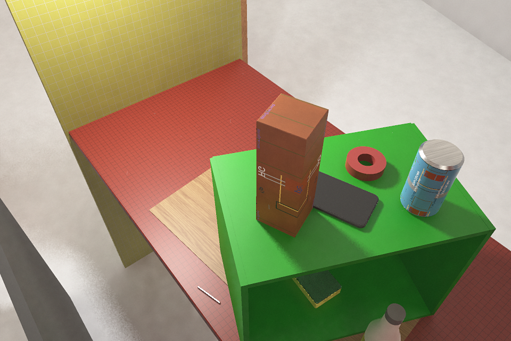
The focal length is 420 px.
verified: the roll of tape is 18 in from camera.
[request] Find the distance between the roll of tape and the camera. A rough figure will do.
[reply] 18 in.
